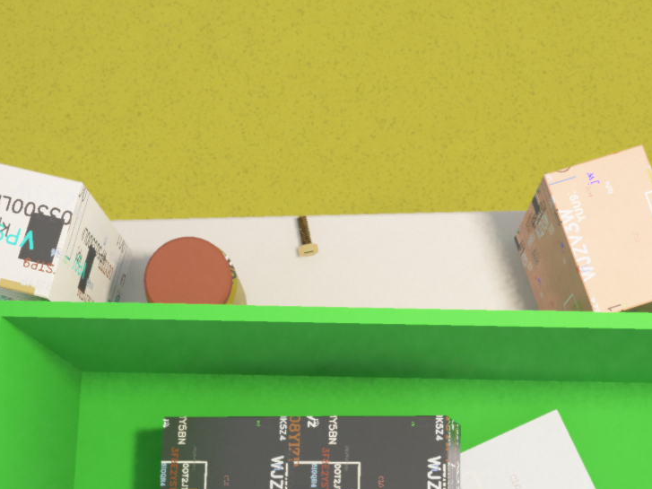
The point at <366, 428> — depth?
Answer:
Approximately 33 inches.
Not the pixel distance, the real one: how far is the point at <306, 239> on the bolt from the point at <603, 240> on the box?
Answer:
roughly 9.6 inches
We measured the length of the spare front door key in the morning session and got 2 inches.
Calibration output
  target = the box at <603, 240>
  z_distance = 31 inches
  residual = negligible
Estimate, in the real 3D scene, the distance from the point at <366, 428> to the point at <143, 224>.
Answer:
I get 9.6 inches.
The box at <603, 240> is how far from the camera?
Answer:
That's given as 31 inches.
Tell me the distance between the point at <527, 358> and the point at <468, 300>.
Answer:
4.9 inches
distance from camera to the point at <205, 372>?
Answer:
The depth is 36.6 inches.
